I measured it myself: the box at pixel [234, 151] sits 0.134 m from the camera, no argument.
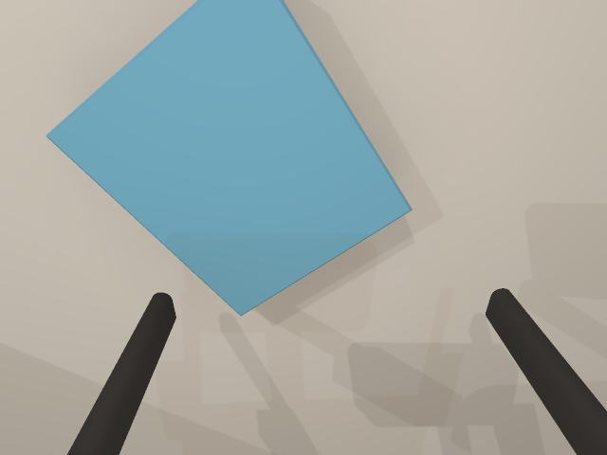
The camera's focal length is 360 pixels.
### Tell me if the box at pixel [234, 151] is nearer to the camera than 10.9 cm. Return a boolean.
false

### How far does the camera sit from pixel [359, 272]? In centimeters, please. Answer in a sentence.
The distance from the camera to pixel [359, 272] is 20 cm.

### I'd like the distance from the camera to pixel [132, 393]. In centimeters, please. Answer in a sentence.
In camera coordinates, pixel [132, 393] has a depth of 11.6 cm.

